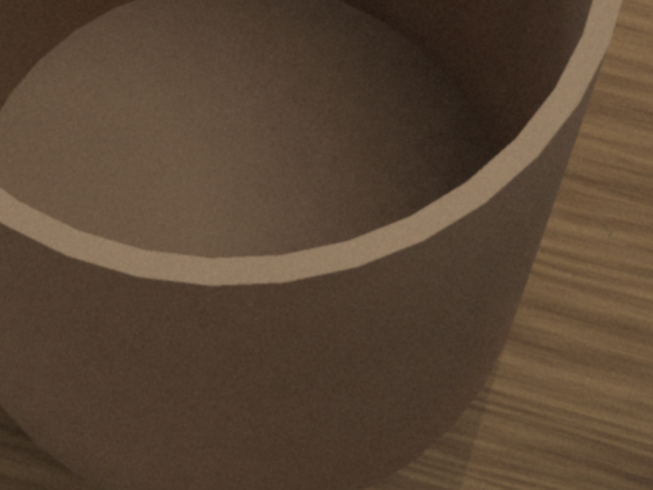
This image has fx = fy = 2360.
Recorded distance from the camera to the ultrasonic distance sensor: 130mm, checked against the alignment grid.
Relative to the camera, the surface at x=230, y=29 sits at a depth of 368mm.
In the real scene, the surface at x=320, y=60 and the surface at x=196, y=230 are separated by 34mm, point to point.
